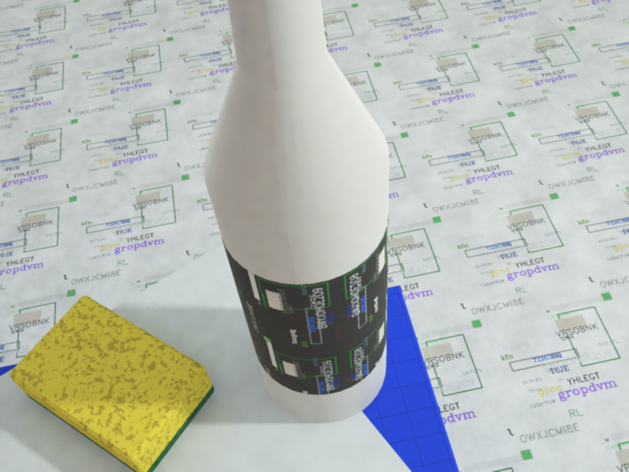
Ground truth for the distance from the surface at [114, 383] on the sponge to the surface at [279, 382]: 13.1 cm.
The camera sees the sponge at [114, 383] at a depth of 54.6 cm.
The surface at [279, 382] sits 52 cm from the camera.
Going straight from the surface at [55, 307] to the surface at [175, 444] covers 123.9 cm.
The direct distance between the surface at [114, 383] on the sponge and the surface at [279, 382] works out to 13.1 cm.
